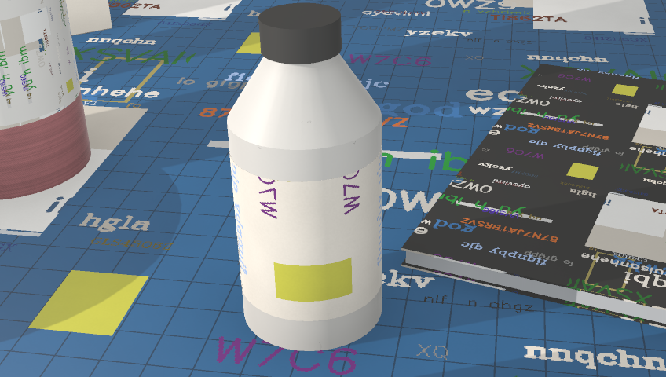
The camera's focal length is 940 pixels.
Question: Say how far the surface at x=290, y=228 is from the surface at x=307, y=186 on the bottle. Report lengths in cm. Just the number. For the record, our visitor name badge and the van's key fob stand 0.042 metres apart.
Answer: 1.9

